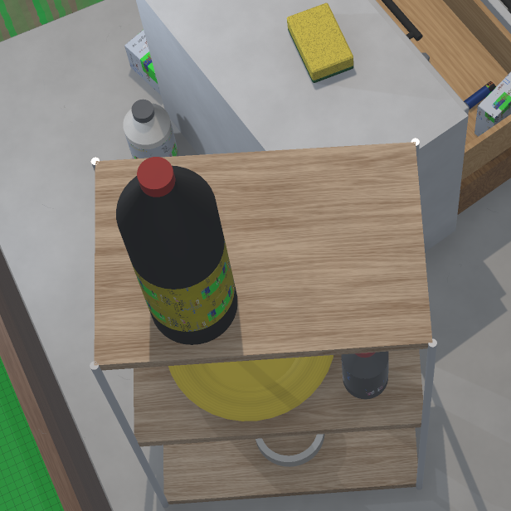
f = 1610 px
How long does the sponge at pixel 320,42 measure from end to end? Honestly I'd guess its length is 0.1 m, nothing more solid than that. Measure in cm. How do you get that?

Distance from the camera: about 198.5 cm
Edge pixels: (305, 10), (335, 75)
Apparent size = sqrt((335 - 305)^2 + (75 - 10)^2) = 72 px
Real size = distance from the camera * apparent size / focal length = 198.5 * 72 / 1610 = 8.9 cm
